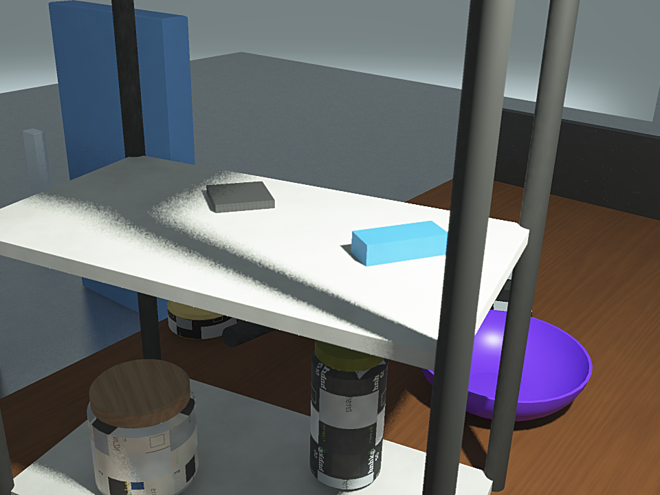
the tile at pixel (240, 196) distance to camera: 60.1 centimeters
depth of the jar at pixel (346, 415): 61.6 centimeters
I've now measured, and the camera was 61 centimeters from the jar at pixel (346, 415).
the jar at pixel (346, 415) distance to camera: 61 centimeters
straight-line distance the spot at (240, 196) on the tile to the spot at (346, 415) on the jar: 19.6 centimeters
